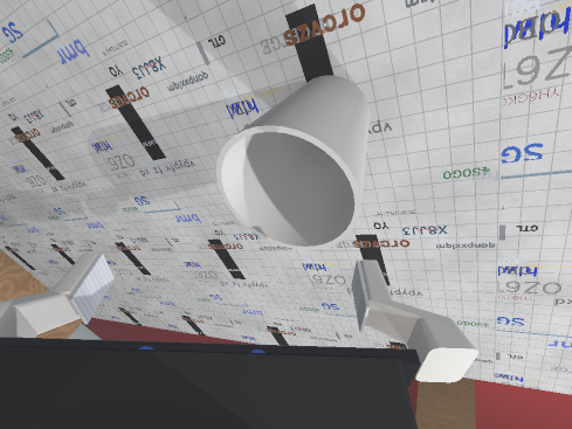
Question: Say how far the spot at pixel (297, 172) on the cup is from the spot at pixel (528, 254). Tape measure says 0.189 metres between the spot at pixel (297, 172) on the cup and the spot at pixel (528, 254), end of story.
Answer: 0.189 metres

